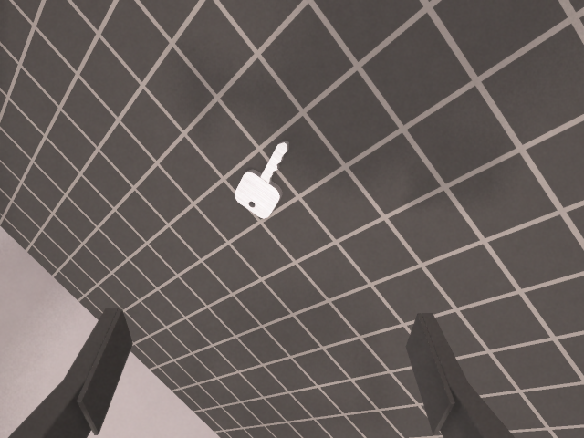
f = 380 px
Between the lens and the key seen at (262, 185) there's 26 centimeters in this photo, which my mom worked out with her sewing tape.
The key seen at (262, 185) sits 26 centimeters from the camera.
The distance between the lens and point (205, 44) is 22.7 centimeters.
